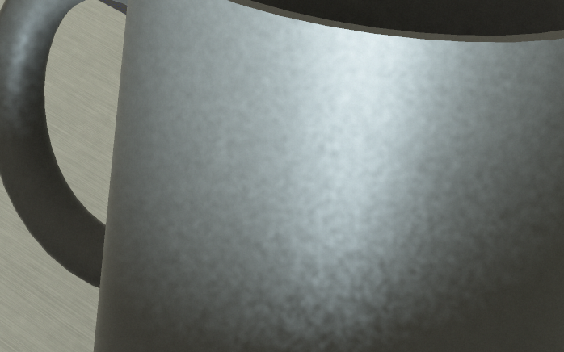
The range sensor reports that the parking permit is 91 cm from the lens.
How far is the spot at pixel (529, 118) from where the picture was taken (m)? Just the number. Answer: 0.366
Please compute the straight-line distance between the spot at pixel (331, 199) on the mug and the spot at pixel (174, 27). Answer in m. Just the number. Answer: 0.034
